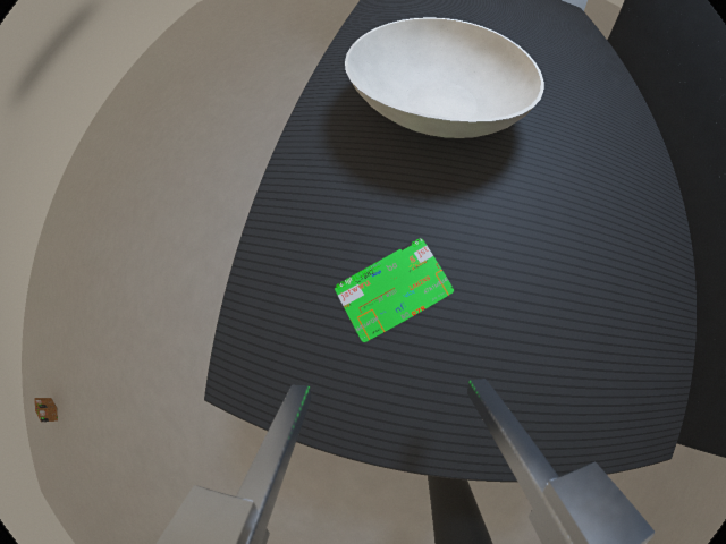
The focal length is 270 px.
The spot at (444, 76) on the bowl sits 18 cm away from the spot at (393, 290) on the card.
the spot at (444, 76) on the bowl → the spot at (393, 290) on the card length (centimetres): 18
